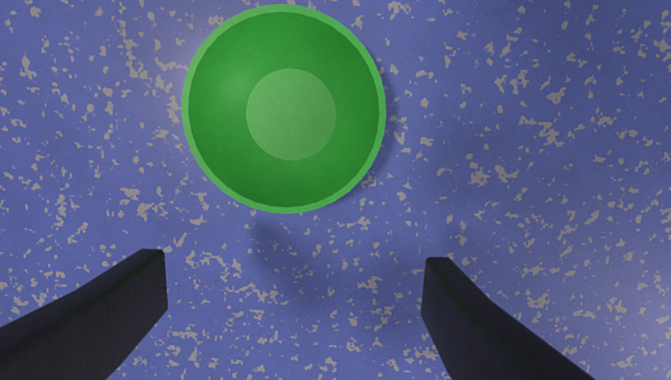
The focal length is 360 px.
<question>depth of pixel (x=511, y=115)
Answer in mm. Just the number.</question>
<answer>185</answer>
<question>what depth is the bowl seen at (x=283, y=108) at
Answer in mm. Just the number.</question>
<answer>181</answer>
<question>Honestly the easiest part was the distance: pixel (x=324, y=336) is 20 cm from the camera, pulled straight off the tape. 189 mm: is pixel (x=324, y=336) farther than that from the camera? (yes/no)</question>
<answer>yes</answer>
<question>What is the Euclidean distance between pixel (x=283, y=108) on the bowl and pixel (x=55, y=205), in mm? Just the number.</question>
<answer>131</answer>
